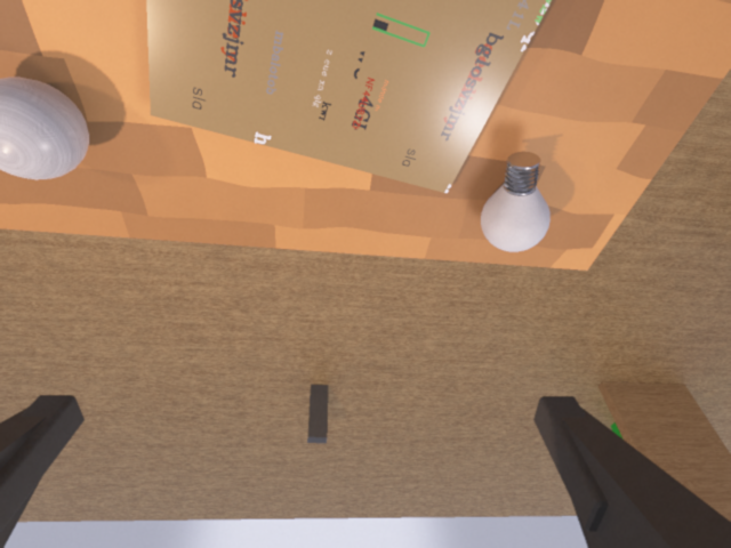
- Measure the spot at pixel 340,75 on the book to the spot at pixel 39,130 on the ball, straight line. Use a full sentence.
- As the crow flies, the spot at pixel 340,75 on the book to the spot at pixel 39,130 on the ball is 199 mm.
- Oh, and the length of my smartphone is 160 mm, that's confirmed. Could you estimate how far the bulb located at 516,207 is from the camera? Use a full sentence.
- Relative to the camera, the bulb located at 516,207 sits at a depth of 341 mm.
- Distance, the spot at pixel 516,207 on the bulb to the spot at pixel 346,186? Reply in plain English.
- Straight-line distance, the spot at pixel 516,207 on the bulb to the spot at pixel 346,186: 146 mm.
